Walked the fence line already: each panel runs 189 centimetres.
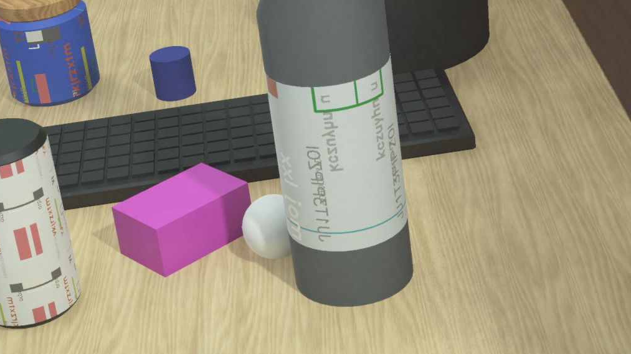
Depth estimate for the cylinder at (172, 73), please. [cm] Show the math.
Actual span: about 3.4 cm
Edges: (153, 77), (193, 70)
Span in the image = sqrt((193 - 153)^2 + (77 - 70)^2) = 41 px
Focal length: about 1430 px
Depth = focal length * actual span / span in the image = 1430 * 3.4 / 41 = 118.6 cm
